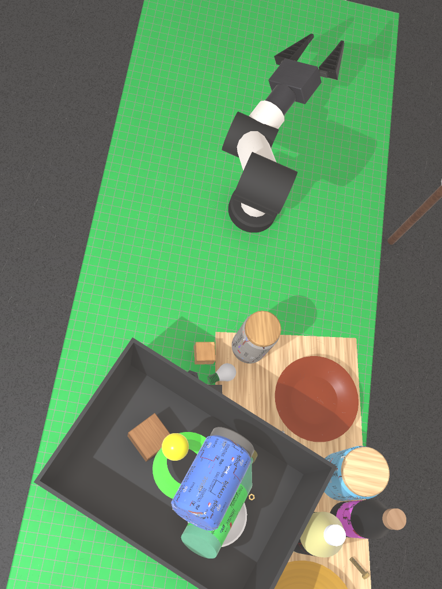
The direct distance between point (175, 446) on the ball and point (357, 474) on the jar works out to 30 centimetres.
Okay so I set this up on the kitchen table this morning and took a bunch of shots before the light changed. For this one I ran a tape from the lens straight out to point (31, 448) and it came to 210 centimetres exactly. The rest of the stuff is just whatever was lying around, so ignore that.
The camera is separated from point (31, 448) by 210 centimetres.
